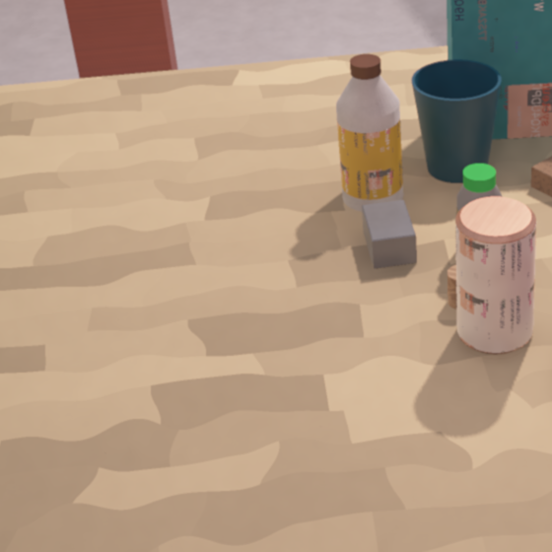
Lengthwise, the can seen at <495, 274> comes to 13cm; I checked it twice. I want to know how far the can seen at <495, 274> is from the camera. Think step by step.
True size ≈ 13.0 cm (given)
Opposite edges: (495, 197), (495, 353)
Size in the image = 353 - 197 = 156 px
Focal length ≈ 1200 px
Distance = focal length × true size / size in the image = 1200 × 13.0 / 156 = 100.0 cm
